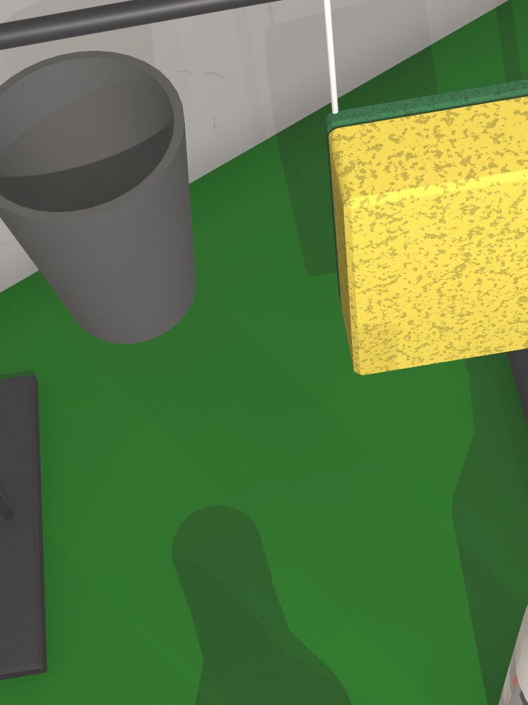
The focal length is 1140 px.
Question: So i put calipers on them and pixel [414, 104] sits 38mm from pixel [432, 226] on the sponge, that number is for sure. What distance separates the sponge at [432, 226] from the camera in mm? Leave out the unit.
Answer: 348

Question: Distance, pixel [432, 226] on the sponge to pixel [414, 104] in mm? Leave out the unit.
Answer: 38

